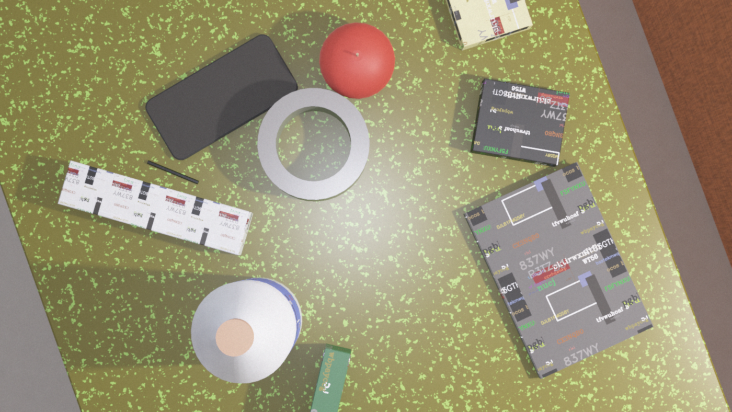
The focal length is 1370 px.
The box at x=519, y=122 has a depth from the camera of 139.9 cm.
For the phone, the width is 7.2 cm.
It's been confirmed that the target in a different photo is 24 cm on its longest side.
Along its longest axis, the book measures 18.7 cm.
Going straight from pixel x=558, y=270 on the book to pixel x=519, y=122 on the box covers 15.7 cm.
